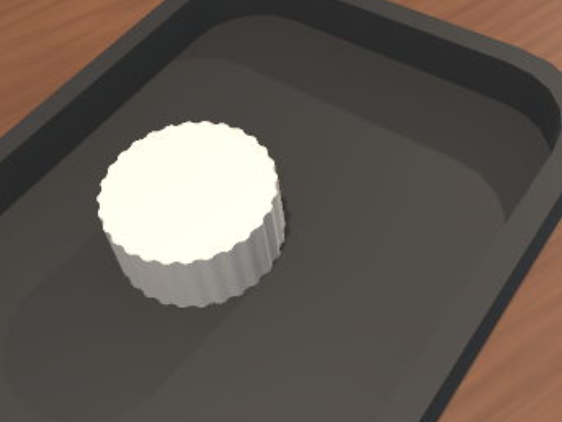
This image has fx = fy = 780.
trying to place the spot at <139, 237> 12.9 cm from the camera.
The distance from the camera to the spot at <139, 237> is 13.1 cm.
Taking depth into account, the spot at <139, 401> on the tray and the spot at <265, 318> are 2.5 cm apart.
